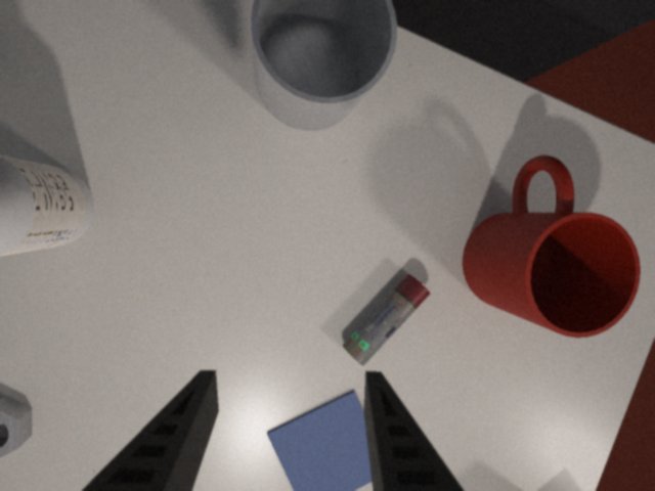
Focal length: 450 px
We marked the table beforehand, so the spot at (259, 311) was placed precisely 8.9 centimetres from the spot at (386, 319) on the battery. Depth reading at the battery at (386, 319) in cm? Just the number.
30.7
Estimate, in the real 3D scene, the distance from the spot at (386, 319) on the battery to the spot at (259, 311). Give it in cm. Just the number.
8.9
